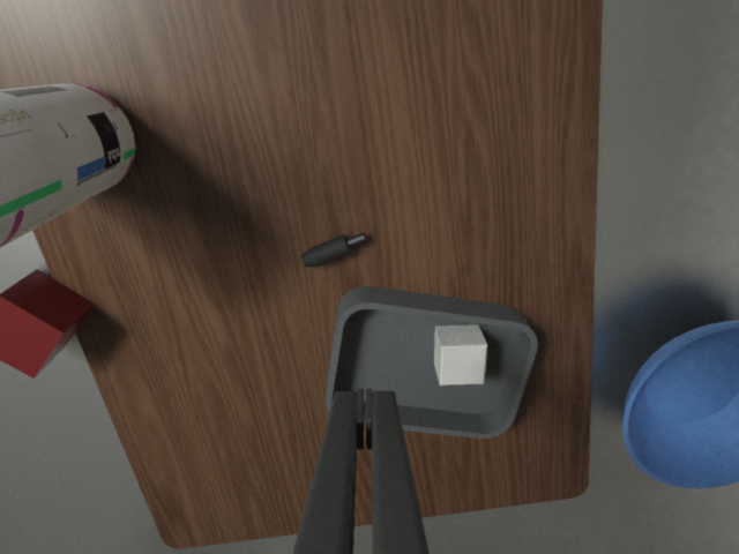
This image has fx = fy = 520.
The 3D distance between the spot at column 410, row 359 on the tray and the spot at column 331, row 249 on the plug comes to 9 centimetres.
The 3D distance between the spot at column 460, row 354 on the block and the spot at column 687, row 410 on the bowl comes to 17 centimetres.
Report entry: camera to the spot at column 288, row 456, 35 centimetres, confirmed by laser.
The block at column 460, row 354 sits 29 centimetres from the camera.
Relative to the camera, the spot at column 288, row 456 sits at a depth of 35 centimetres.
